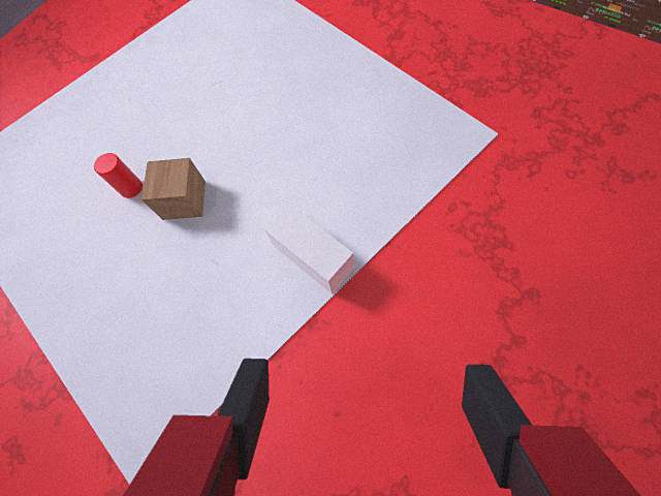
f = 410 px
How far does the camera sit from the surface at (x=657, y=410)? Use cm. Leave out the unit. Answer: 25
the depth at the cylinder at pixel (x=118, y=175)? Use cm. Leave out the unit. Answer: 31.3
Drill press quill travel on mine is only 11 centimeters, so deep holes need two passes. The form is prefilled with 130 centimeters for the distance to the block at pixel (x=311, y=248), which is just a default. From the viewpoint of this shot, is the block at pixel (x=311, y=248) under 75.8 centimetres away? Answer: Yes
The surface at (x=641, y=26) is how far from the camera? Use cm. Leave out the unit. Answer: 122
